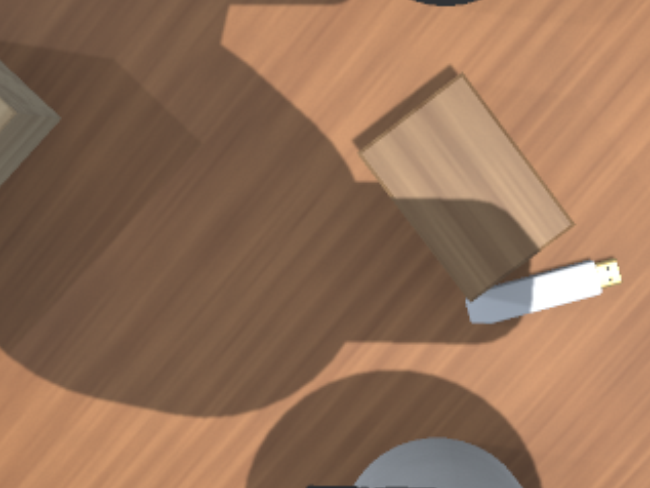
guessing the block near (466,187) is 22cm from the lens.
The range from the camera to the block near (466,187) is 25.8cm.
